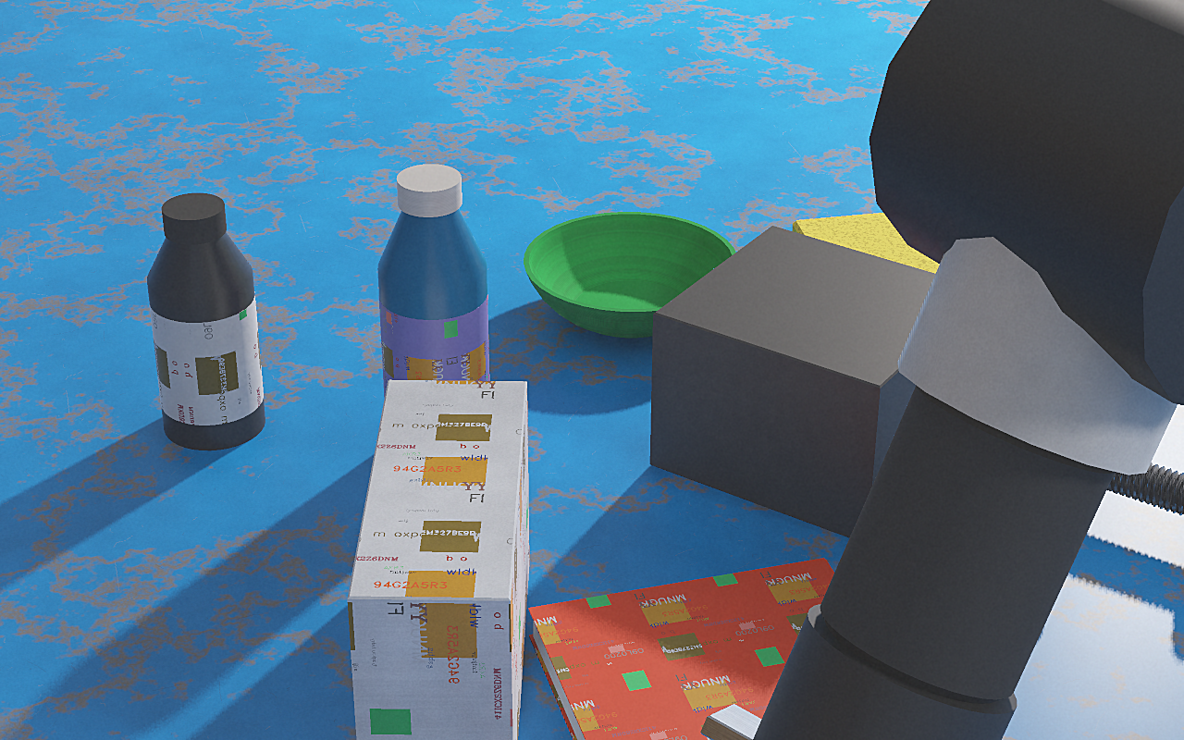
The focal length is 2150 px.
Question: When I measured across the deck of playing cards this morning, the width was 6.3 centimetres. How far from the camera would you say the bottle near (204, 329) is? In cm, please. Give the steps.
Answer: Actual span ≈ 5.0 cm
Edge pixels: (152, 326), (256, 316)
Apparent span = √((256 - 152)² + (326 - 316)²) = 104 px
Distance = focal length · actual span / apparent span = 2150 · 5.0 / 104 = 103.4 cm
